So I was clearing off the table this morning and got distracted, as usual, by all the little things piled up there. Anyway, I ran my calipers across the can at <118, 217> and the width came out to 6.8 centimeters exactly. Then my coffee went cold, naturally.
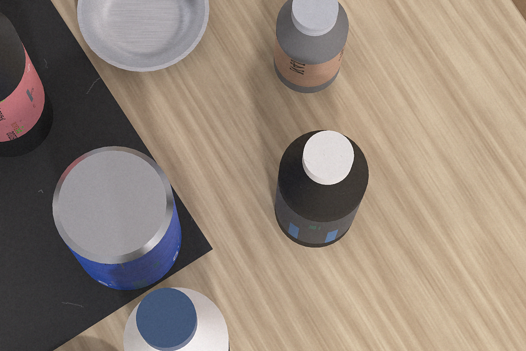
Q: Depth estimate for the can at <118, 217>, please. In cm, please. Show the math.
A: Real size ≈ 6.8 cm (as stated)
Endpoints: (59, 233), (175, 204)
Size in the image = √((175 − 59)² + (233 − 204)²) = 120 px
Focal length ≈ 1220 px
Depth = focal length × real size ÷ size in the image = 1220 × 6.8 ÷ 120 = 69.1 cm
